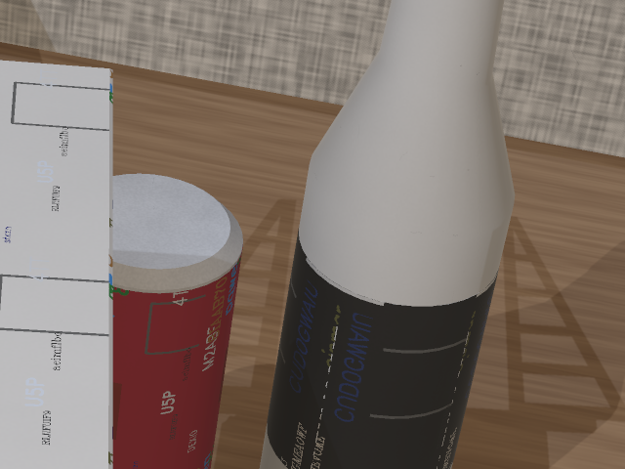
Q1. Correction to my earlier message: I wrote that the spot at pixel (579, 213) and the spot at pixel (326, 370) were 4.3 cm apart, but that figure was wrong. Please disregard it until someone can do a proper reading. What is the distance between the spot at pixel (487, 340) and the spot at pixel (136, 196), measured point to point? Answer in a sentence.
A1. Between the spot at pixel (487, 340) and the spot at pixel (136, 196), the distance is 22.8 cm.

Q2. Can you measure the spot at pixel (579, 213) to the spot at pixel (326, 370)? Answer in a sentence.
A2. As the crow flies, the spot at pixel (579, 213) to the spot at pixel (326, 370) is 26.7 cm.

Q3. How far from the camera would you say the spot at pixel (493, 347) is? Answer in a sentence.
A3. Measured from the camera, the spot at pixel (493, 347) is 75.9 cm away.

